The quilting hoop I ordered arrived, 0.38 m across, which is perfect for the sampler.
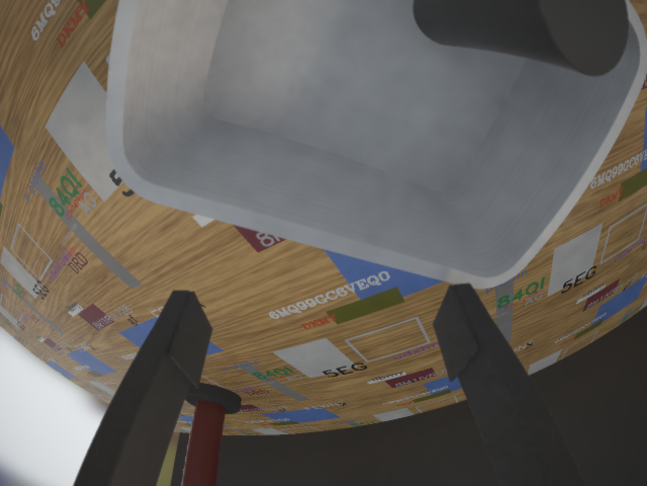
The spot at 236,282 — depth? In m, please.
around 0.207 m
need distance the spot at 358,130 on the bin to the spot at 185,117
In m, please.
around 0.081 m
